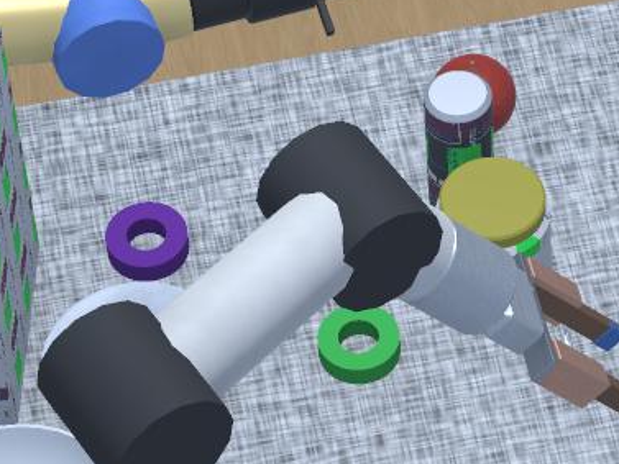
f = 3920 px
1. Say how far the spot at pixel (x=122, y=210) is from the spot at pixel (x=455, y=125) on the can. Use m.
Straight line: 0.29 m.
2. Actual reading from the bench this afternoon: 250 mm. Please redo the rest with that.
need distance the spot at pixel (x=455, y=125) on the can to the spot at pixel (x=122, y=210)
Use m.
Straight line: 0.25 m.
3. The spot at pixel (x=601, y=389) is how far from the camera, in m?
The depth is 2.42 m.
